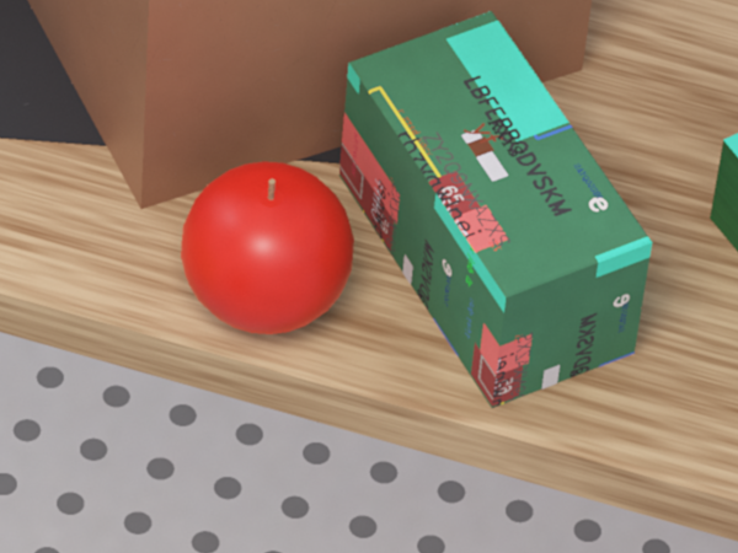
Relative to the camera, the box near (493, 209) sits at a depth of 2.08 m.
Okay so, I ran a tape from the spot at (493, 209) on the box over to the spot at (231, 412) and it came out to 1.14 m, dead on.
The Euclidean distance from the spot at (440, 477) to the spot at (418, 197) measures 1.09 m.
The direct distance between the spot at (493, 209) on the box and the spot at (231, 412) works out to 1.14 m.
